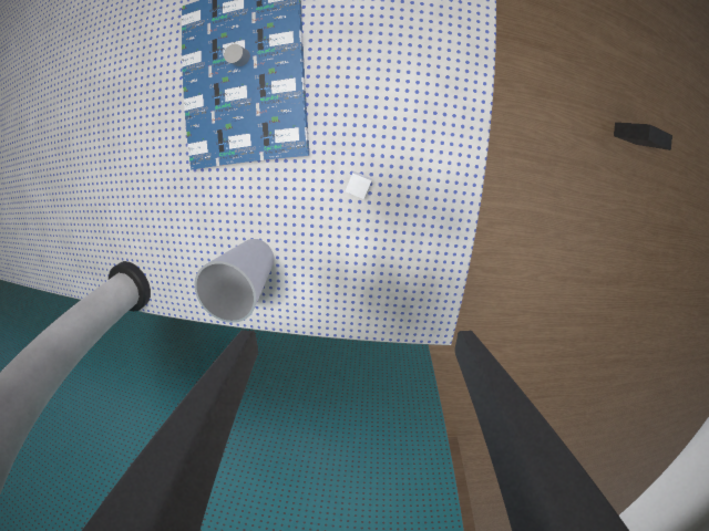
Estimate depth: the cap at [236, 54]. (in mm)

I'd say 309 mm.

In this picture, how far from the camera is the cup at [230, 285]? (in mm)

About 410 mm.

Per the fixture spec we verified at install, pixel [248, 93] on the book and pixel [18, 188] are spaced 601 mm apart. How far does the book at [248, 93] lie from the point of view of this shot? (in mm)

350 mm from the camera.

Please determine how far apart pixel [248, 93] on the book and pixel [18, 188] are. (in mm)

601 mm, going by the figure you gave.

